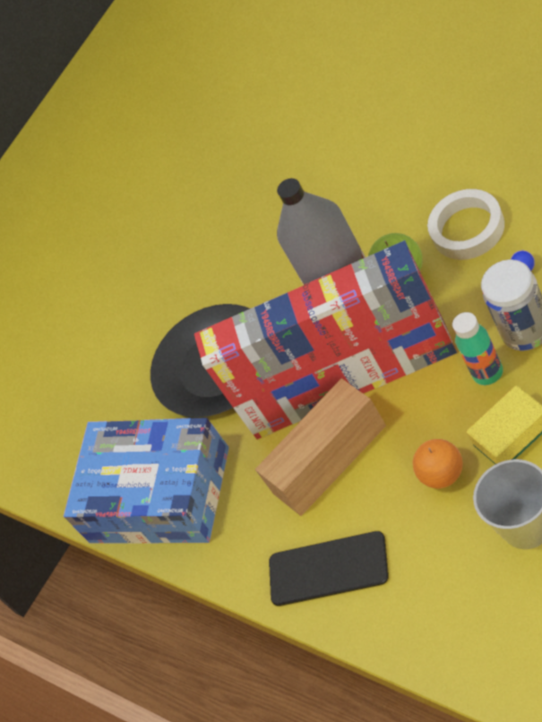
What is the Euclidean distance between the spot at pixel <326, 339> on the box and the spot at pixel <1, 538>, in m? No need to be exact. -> 1.1
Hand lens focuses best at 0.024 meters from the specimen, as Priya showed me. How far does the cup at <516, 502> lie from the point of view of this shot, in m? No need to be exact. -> 2
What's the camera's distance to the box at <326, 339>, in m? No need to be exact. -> 2.1
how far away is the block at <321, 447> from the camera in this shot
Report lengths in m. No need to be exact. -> 2.1
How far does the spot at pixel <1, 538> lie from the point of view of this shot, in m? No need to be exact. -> 3
